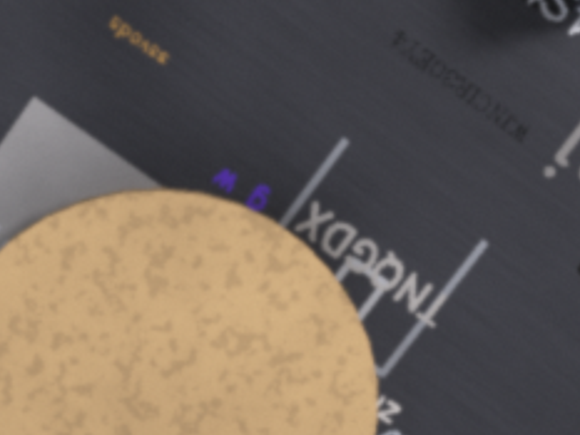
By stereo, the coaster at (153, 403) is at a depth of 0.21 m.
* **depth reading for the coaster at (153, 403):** 0.21 m
